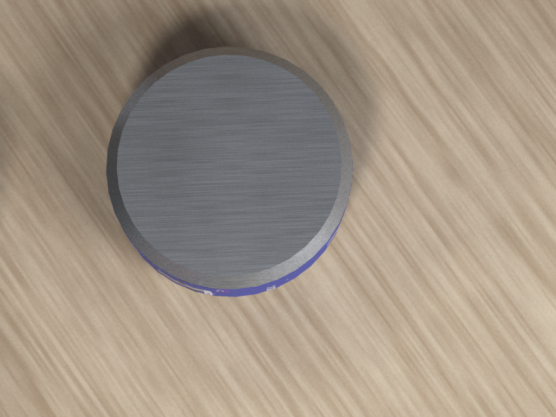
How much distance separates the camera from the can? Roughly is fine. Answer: I'd estimate 55 centimeters.
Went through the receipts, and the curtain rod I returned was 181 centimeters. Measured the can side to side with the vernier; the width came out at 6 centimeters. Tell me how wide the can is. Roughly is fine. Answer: According to the information above, 6 centimeters.
